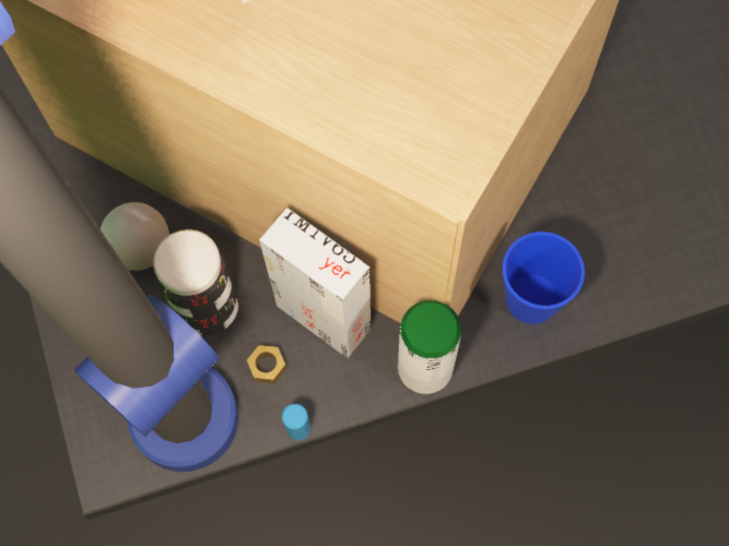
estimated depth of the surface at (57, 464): 192.2 centimeters
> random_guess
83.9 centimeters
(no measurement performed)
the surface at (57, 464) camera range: 192.2 centimeters
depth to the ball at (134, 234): 110.5 centimeters
